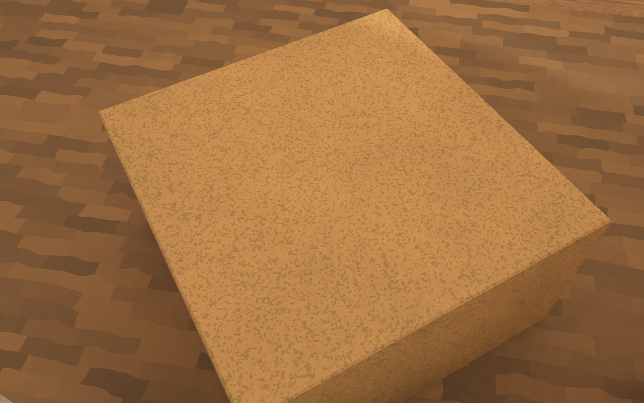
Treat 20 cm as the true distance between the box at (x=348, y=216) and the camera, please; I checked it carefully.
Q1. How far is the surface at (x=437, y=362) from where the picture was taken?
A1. 21.9 cm.

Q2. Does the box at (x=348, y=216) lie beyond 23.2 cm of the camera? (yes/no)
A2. No.

